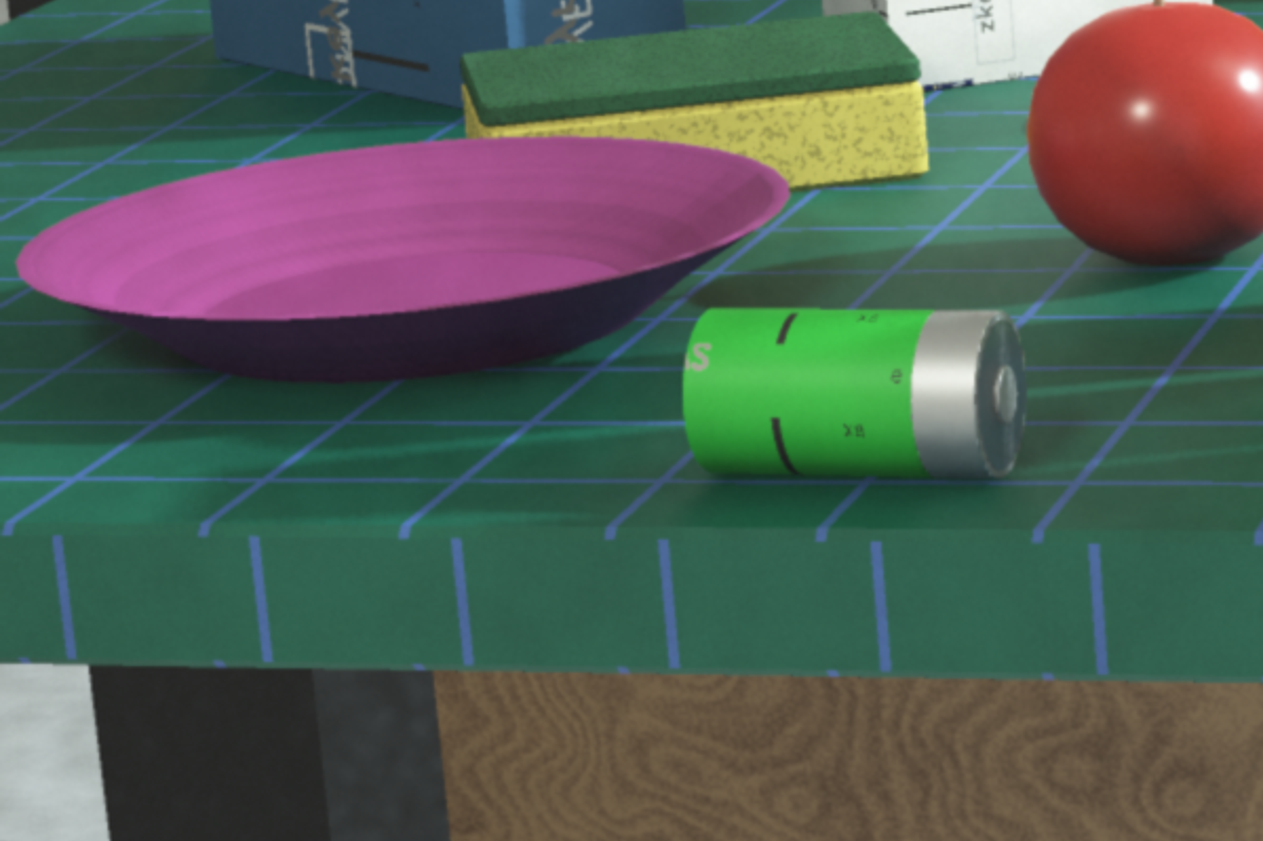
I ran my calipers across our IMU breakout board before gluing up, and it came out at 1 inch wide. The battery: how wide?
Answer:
About 1.3 inches.
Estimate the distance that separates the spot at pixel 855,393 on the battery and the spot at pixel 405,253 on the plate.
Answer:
About 9.8 inches.
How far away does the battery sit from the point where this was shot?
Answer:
About 38.5 inches.
